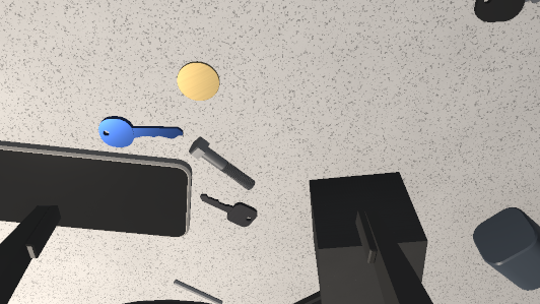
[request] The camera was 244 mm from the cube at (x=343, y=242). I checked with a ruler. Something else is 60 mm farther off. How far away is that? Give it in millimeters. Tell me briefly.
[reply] Going by the figure you gave, it's 304 mm.
